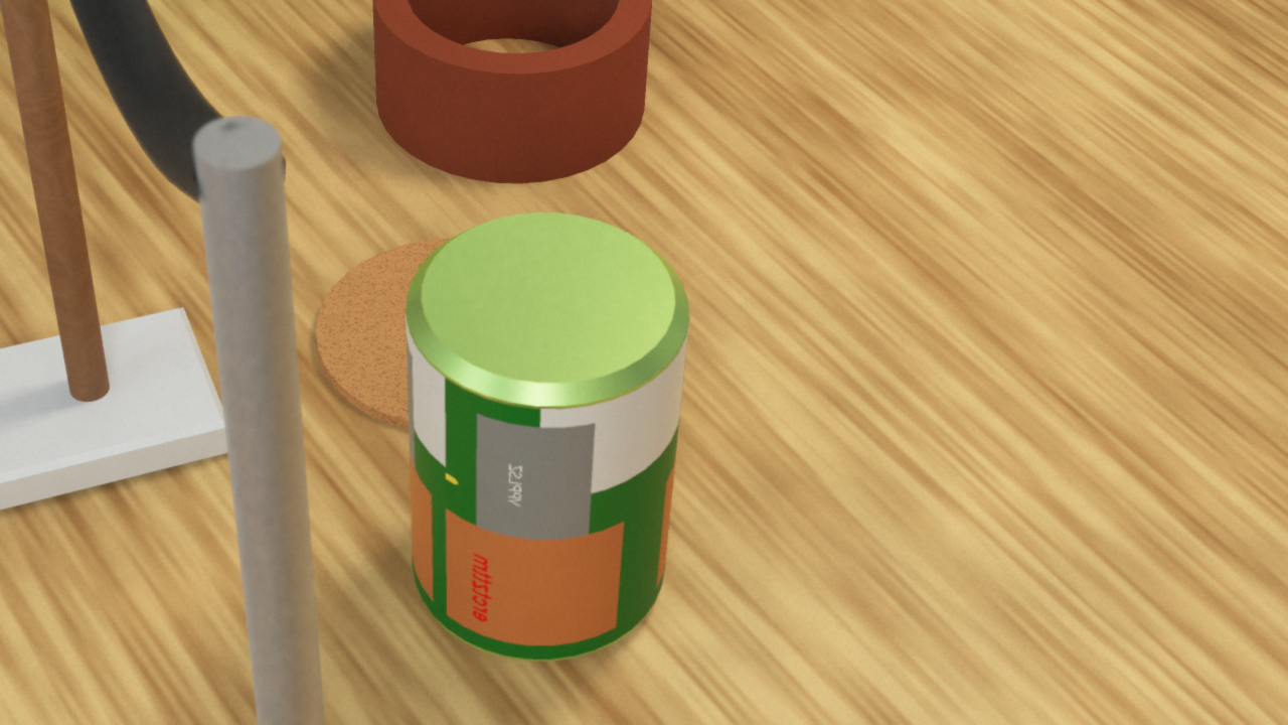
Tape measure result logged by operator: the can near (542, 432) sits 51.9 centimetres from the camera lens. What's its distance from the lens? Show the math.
Distance = 51.9 cm (from the question)
There's nothing to calculate: the depth is 51.9 cm.
